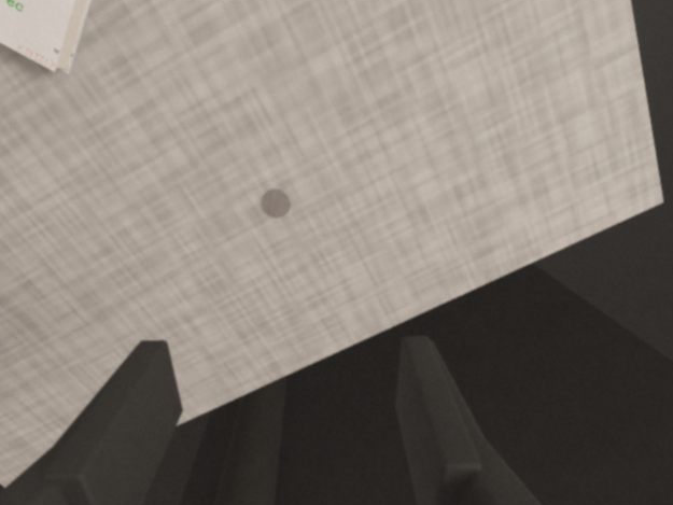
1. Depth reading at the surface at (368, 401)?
21 inches
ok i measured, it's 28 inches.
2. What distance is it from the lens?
28 inches
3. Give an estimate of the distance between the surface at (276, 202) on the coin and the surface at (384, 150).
4 inches
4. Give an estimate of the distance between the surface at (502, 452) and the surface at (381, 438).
8 inches
